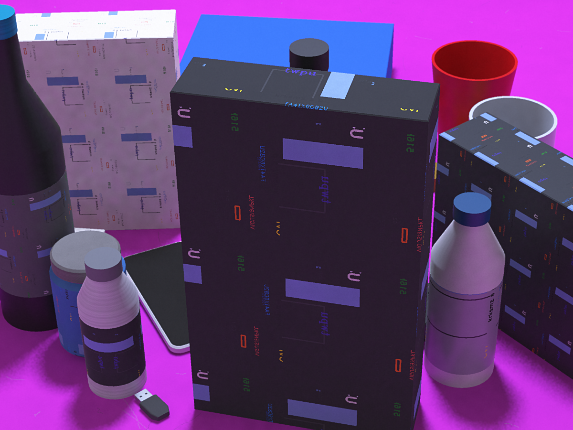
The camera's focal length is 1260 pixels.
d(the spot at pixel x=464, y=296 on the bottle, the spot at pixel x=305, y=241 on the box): 0.166 m
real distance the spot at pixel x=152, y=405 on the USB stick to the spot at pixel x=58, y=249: 0.156 m
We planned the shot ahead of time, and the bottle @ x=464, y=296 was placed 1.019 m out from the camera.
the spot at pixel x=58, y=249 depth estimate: 1.079 m
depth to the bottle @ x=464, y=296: 1.019 m
